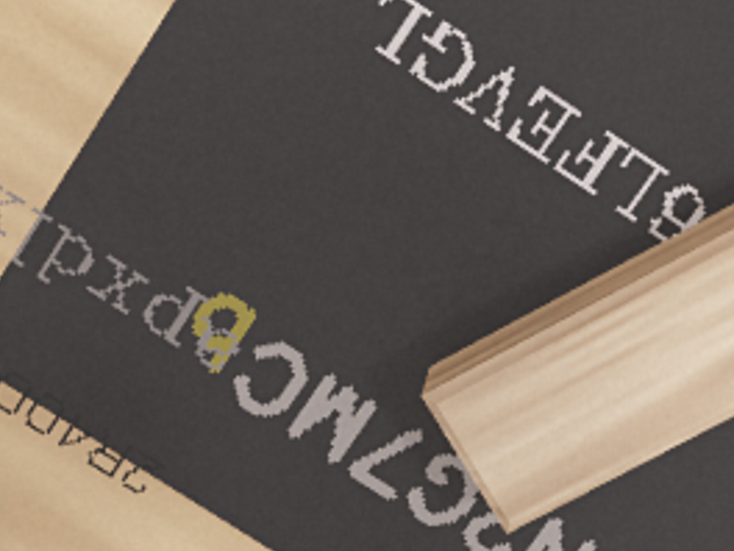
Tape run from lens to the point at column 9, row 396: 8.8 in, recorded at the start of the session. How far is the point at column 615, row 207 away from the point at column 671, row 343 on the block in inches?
0.7 in
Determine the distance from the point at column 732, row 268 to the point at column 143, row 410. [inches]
2.9 in
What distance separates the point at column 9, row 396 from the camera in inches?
8.8 in
